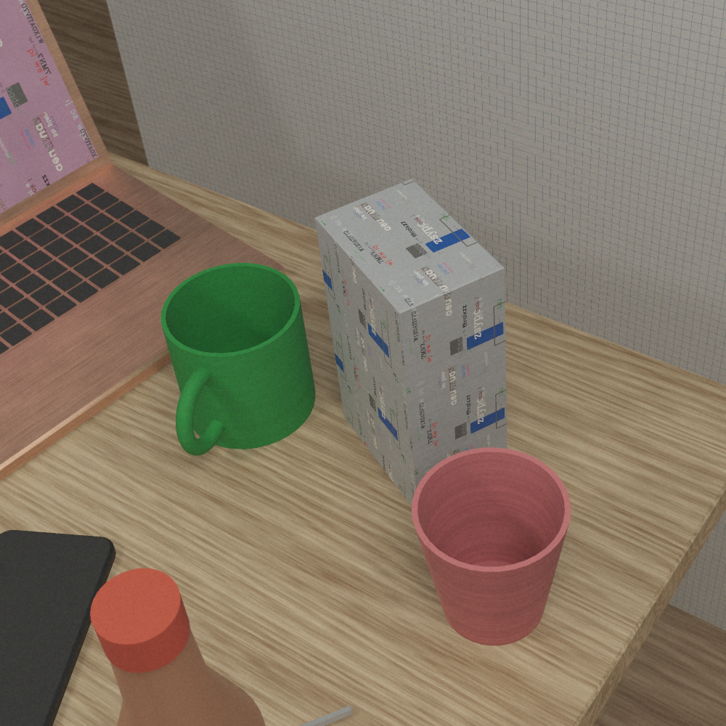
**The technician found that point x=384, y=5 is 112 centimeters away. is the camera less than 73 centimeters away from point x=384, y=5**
no

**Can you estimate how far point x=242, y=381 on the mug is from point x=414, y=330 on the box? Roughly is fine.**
15 centimeters

